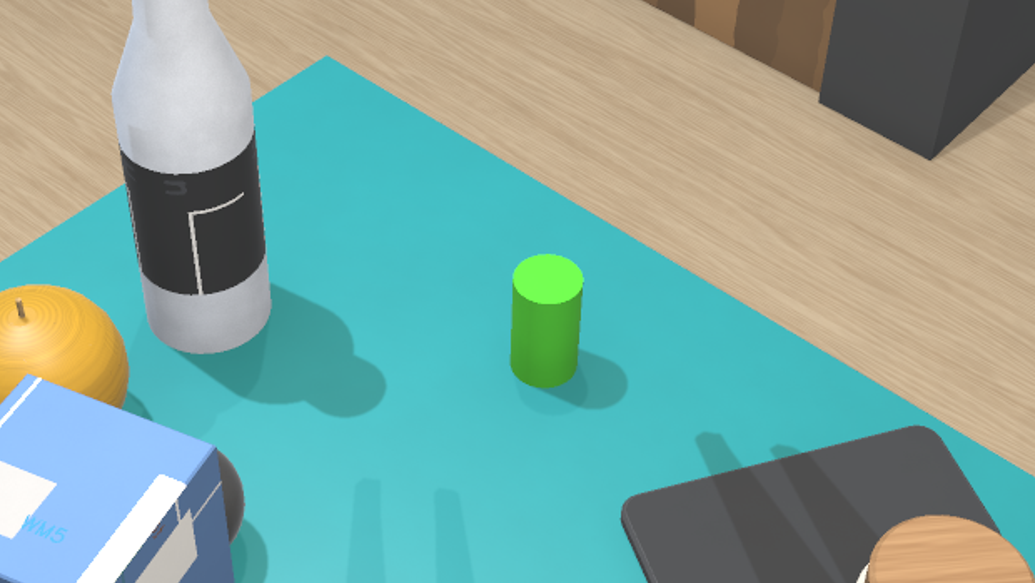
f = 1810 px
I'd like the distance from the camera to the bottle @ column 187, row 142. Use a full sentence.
The distance between the lens and the bottle @ column 187, row 142 is 0.773 metres.
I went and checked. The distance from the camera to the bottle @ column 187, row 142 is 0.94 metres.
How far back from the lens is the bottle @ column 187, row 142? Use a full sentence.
The z-distance from the camera to the bottle @ column 187, row 142 is 0.94 metres.
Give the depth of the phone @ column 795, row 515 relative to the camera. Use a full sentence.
The phone @ column 795, row 515 is at a depth of 0.965 metres.
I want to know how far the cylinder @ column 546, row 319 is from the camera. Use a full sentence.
The camera sees the cylinder @ column 546, row 319 at a depth of 1 metre.
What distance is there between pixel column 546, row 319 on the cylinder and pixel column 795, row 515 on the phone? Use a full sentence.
Going straight from pixel column 546, row 319 on the cylinder to pixel column 795, row 515 on the phone covers 0.171 metres.
